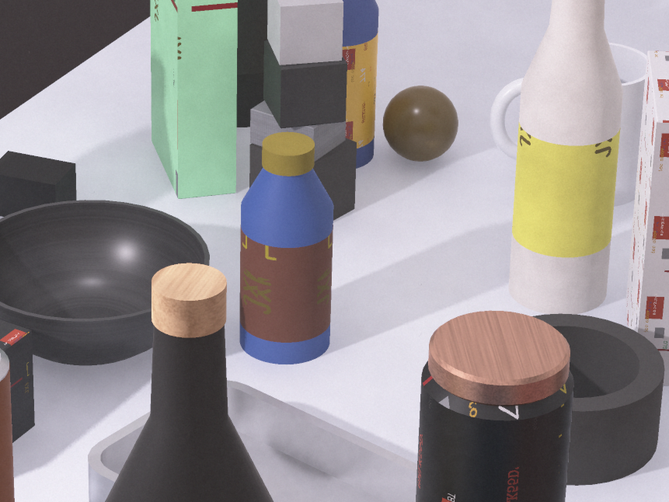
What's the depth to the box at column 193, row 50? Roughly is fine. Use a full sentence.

Seen from the camera, the box at column 193, row 50 lies at a depth of 1.8 meters.

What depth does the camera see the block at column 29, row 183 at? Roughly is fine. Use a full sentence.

Along the camera's viewing axis, the block at column 29, row 183 is 1.8 meters out.

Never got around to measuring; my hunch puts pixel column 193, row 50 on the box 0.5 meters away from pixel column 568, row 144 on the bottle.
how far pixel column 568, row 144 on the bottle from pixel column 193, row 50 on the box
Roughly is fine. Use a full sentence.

From pixel column 568, row 144 on the bottle to pixel column 193, row 50 on the box it is 0.3 meters.

